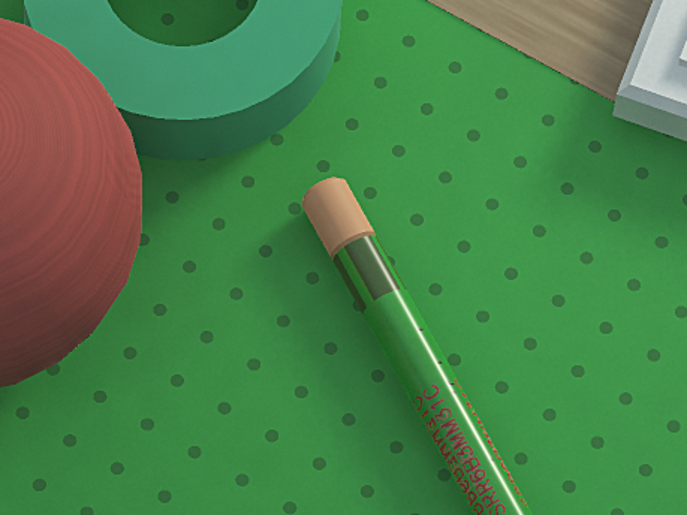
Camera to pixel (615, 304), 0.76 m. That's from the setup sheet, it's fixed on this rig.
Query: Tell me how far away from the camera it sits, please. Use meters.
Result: 0.76
